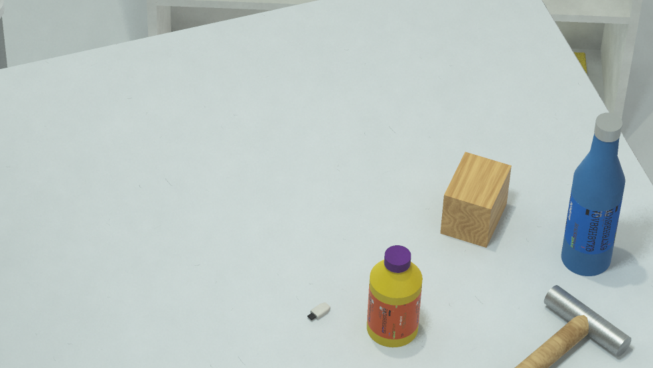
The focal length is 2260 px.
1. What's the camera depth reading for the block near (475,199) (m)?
2.66 meters.
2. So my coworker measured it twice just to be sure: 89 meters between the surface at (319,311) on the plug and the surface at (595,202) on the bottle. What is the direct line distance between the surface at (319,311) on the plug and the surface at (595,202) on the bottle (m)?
89 meters can't be right. It looks like about 0.34 meters.
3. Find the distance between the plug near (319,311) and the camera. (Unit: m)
2.62 meters.
